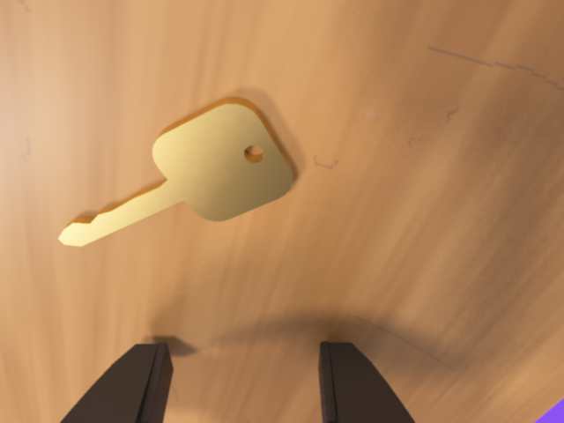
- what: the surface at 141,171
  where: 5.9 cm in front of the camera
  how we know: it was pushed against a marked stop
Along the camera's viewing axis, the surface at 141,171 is 5.9 cm out.
